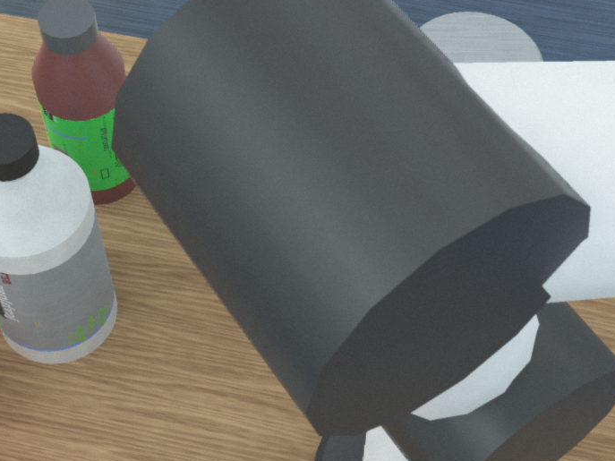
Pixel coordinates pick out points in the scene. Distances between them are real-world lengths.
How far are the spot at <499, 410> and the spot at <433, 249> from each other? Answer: Around 18 cm.
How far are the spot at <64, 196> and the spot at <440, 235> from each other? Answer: Around 34.5 cm.
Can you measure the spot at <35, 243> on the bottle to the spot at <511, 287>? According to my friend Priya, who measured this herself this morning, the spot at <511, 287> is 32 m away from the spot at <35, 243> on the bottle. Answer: About 32 cm, going by the photo. Is 32 m a typo?
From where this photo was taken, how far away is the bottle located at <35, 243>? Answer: Around 56.8 cm.
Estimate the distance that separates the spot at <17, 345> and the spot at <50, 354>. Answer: Around 1.9 cm.
